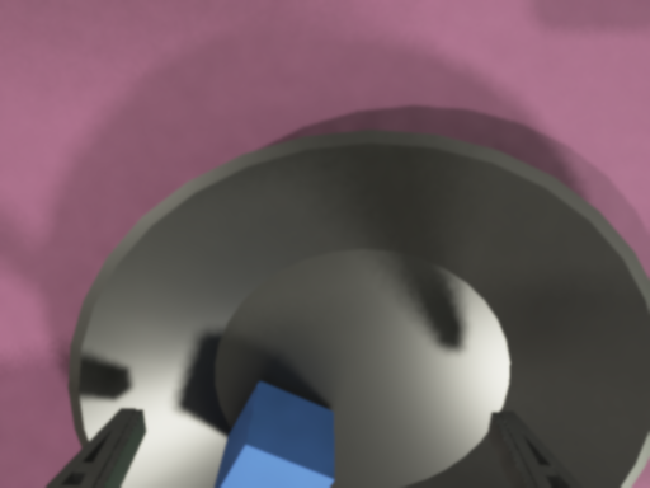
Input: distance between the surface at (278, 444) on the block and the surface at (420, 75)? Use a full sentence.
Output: The segment joining the surface at (278, 444) on the block and the surface at (420, 75) has a length of 10.8 cm.
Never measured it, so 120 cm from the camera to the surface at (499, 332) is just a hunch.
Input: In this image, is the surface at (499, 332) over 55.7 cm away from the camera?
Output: nope
